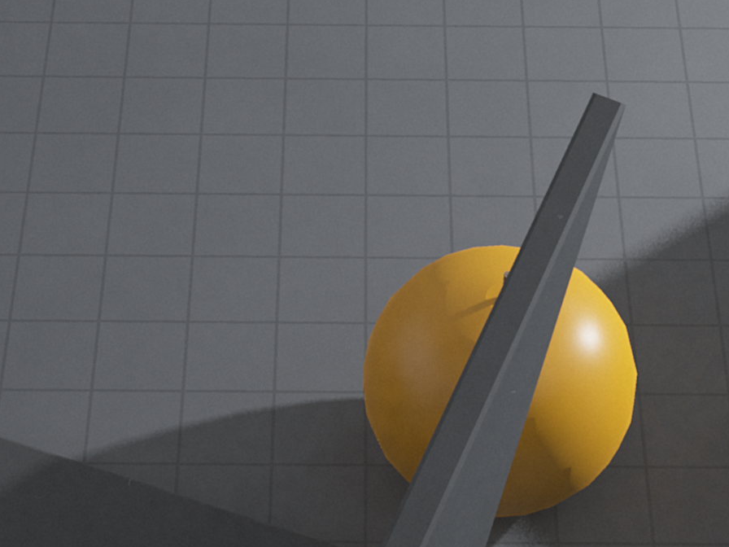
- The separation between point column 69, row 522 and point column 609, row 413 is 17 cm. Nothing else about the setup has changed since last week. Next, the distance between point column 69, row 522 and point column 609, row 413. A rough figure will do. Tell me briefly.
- Using the given value, 17 cm.
